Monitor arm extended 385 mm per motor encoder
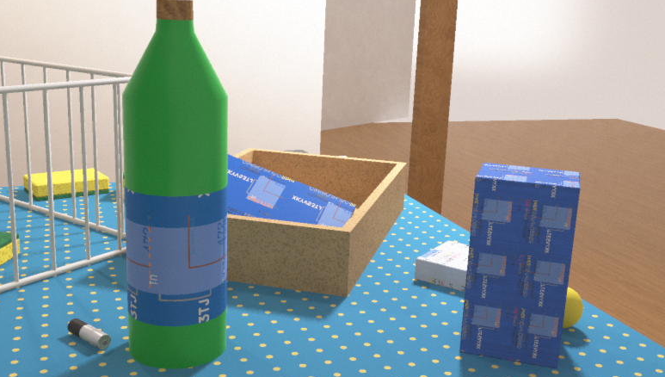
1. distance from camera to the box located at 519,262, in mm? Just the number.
670
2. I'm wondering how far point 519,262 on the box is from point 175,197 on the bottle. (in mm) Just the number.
306
